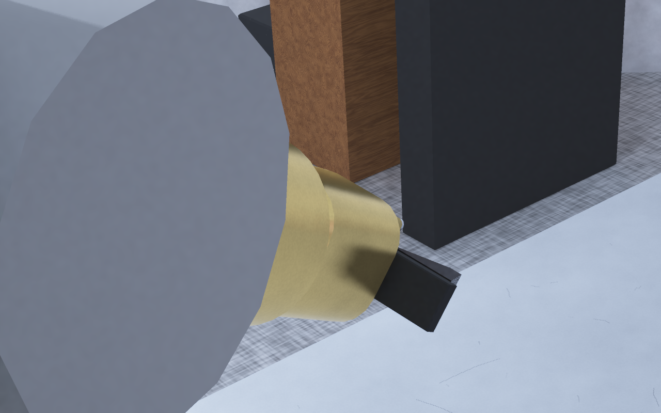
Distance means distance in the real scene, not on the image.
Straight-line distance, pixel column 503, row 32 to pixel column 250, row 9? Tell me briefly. Approximately 85 cm.
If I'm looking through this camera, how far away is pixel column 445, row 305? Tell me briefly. Maybe 43.2 cm.
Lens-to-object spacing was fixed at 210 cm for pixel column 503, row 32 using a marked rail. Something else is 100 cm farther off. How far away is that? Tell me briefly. That comes to 310 cm.
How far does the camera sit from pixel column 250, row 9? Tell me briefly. It's 279.6 cm away.
